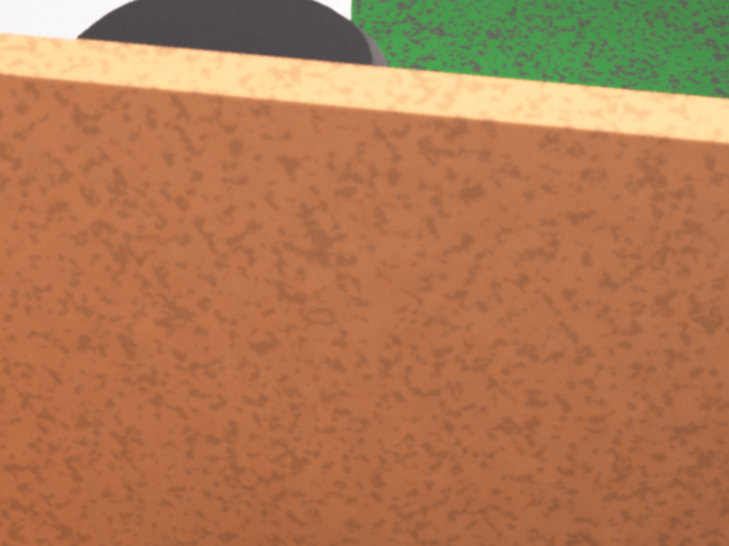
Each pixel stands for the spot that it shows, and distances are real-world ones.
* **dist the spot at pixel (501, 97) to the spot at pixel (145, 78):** 5.1cm
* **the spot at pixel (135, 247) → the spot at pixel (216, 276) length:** 1.3cm
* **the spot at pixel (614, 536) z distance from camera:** 26.7cm
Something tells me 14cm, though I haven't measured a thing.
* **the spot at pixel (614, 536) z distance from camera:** 26.7cm
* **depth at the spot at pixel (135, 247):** 23.8cm
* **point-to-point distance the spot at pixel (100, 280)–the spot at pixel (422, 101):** 6.2cm
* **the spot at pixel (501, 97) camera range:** 21.8cm
